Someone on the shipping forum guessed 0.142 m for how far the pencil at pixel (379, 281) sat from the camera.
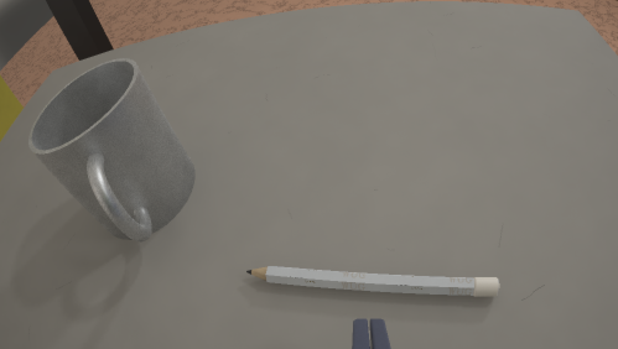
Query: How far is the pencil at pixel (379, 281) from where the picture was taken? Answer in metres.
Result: That's 0.188 m.
